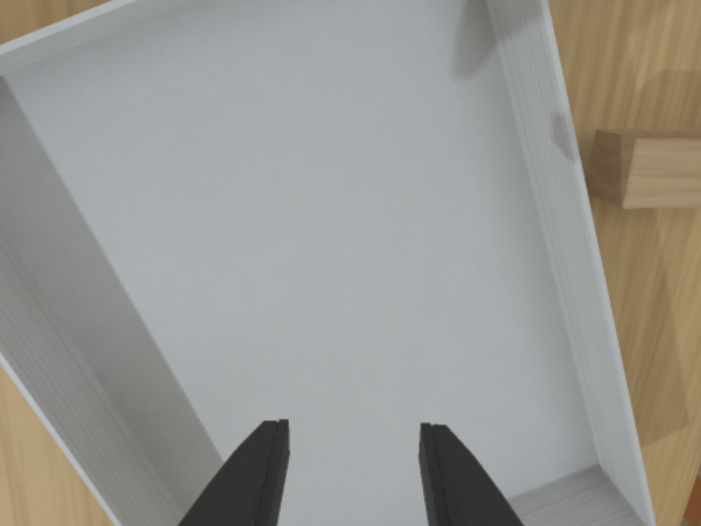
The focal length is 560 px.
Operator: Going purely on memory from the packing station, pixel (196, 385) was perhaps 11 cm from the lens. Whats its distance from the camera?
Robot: about 23.3 cm
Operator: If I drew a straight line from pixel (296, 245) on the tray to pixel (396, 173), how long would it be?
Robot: about 4.7 cm
